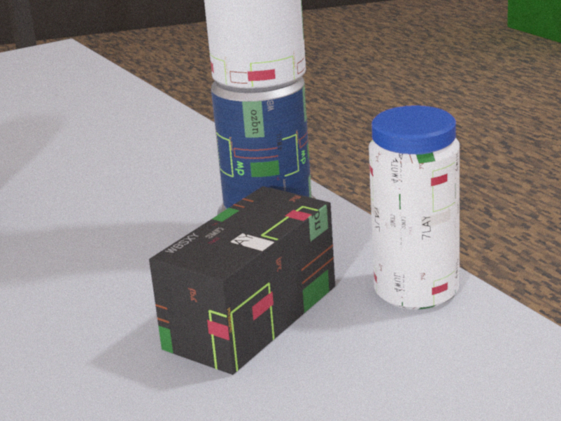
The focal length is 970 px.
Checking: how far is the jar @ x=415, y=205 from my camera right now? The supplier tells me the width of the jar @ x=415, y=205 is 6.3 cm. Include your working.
Real span = 6.3 cm (from the question)
Edges: (371, 207), (458, 207)
Span in pixels = 458 - 371 = 87 px
Depth = focal length * real span / span in pixels = 970 * 6.3 / 87 = 70.2 cm
